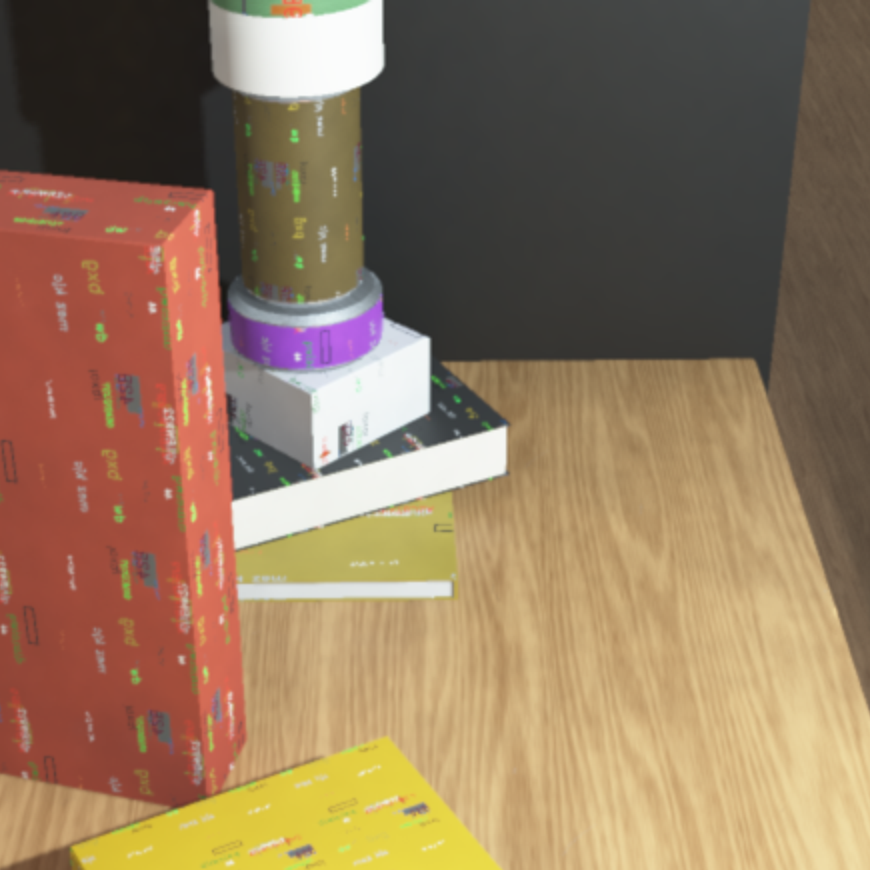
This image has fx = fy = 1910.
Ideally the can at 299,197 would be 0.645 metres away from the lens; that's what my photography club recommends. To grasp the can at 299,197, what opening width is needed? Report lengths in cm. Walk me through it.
Distance ~ 100.1 cm
Edges: (239, 198), (361, 195)
Span in pixels = sqrt((361 - 239)**2 + (198 - 195)**2) = 122 px
True span = distance * span in pixels / focal length = 100.1 * 122 / 1910 = 6.4 cm
